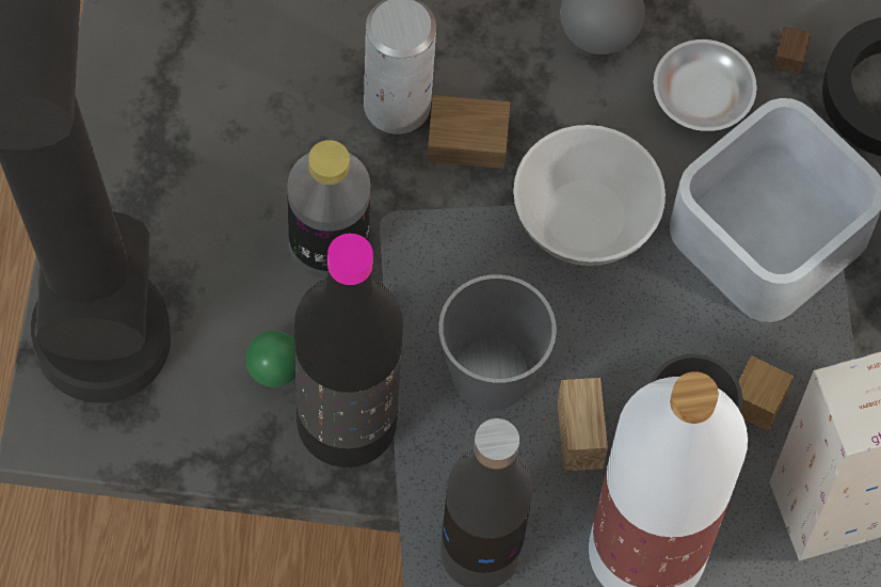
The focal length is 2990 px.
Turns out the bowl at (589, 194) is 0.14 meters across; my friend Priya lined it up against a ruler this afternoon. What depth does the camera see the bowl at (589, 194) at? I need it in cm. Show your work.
Real size = 14.0 cm (as stated)
Opposite edges: (514, 195), (665, 195)
Size in the image = 665 − 514 = 151 px
Depth = focal length × real size / size in the image = 2990 × 14.0 / 151 = 277.2 cm
